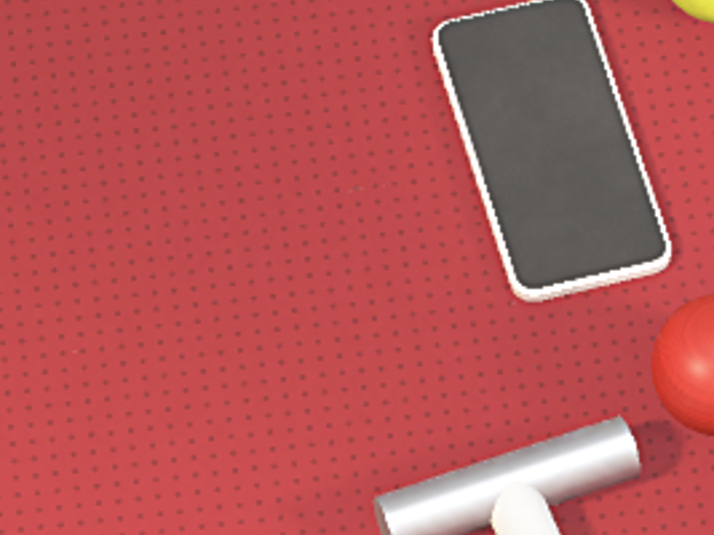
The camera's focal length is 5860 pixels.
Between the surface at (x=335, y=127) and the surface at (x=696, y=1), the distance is 0.6 feet.
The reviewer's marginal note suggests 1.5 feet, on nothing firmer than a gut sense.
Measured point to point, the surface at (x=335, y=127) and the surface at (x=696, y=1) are 0.6 feet apart.
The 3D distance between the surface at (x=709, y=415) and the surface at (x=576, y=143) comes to 0.5 feet.
